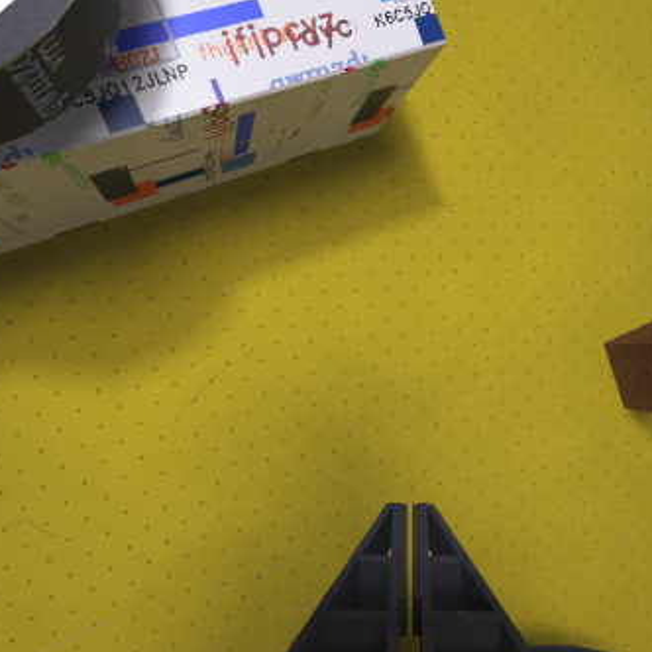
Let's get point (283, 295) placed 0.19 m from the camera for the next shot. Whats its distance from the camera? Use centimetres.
21.2cm
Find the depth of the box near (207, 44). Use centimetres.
13.9cm
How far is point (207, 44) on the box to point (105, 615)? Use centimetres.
17.6cm
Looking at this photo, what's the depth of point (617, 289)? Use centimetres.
23.9cm
